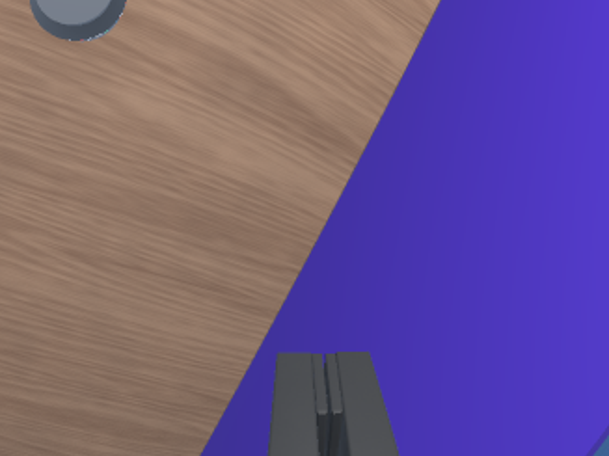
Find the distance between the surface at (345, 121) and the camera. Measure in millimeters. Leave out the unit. 315
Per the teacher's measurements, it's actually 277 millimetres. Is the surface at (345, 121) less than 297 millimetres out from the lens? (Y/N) Y
